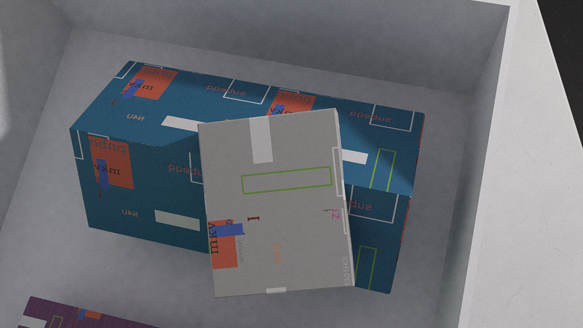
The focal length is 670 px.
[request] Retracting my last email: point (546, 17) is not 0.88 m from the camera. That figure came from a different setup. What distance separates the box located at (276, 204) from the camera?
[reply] About 0.327 m
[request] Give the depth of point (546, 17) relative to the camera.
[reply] About 1.149 m
